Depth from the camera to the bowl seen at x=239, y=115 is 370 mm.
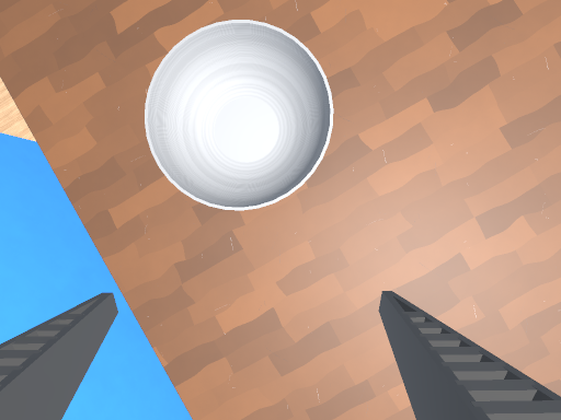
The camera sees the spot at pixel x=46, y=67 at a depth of 387 mm.
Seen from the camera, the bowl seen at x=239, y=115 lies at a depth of 370 mm.
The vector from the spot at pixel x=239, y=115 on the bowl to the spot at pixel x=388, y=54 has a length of 204 mm.
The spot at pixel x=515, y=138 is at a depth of 358 mm.
